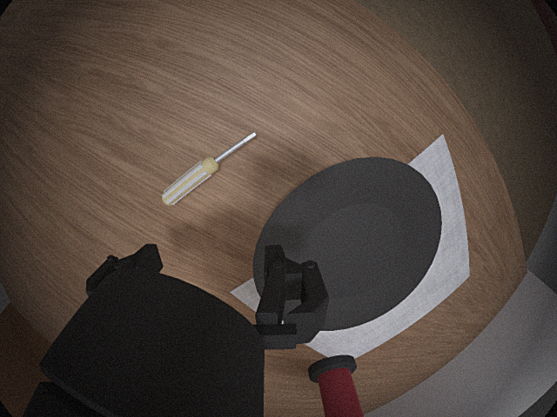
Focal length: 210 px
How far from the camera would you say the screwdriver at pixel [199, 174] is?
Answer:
0.156 m
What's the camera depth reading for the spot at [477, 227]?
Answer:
0.218 m
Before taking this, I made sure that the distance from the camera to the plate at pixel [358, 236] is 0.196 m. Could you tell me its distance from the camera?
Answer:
0.196 m
